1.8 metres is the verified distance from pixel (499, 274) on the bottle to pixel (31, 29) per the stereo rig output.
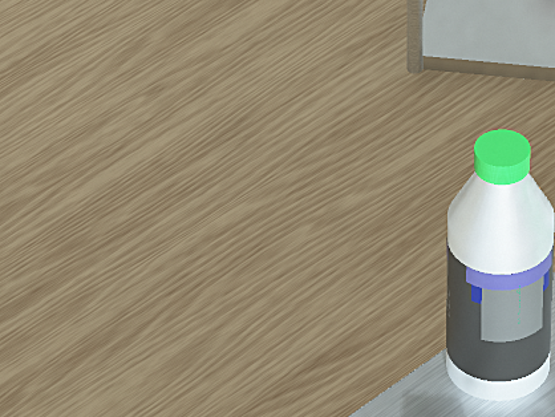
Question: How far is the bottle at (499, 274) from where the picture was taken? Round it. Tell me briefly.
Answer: It's 2.4 metres away.

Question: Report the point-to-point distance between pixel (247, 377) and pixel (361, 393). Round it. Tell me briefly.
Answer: Straight line: 0.1 metres.

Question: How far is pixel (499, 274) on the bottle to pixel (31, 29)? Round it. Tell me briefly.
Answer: I'll go with the given 1.8 metres.

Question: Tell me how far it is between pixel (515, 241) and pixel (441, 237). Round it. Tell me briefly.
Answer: 1.5 metres

